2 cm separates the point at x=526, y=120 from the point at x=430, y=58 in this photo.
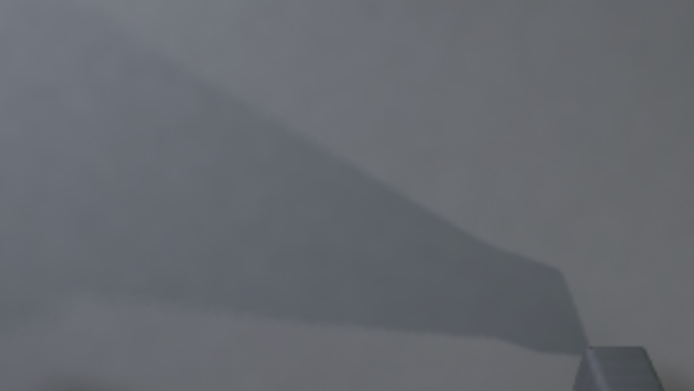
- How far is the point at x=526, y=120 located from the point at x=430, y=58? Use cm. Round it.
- 2 cm
